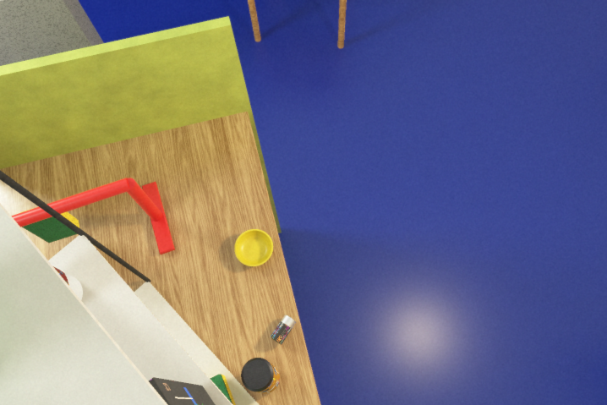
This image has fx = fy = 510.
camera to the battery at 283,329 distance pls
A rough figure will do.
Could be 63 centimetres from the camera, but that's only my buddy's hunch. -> 96 centimetres
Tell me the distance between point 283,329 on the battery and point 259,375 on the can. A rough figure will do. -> 14 centimetres
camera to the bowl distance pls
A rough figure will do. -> 104 centimetres
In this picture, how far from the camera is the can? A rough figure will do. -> 82 centimetres
